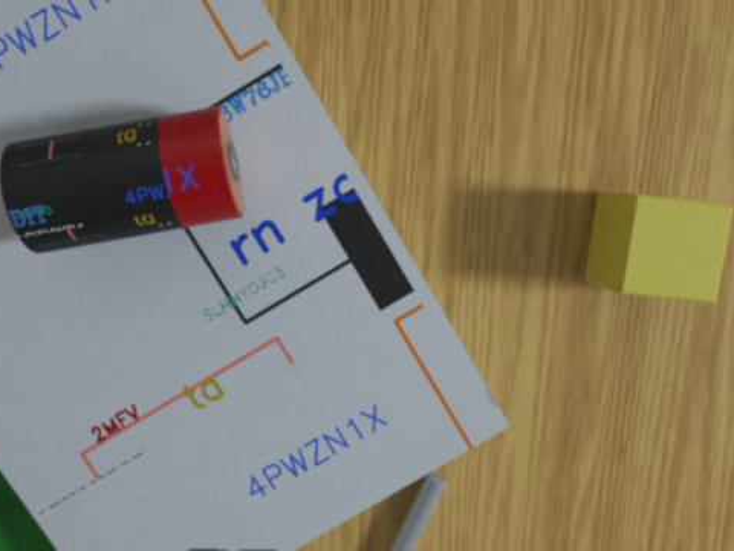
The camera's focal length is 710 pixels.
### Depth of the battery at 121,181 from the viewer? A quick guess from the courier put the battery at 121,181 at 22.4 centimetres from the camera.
Close to 19.1 centimetres.

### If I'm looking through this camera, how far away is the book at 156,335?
The book at 156,335 sits about 23.1 centimetres away.

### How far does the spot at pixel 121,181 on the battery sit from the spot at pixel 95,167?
0.8 centimetres or so.

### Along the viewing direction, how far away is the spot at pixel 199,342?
Approximately 23.2 centimetres.

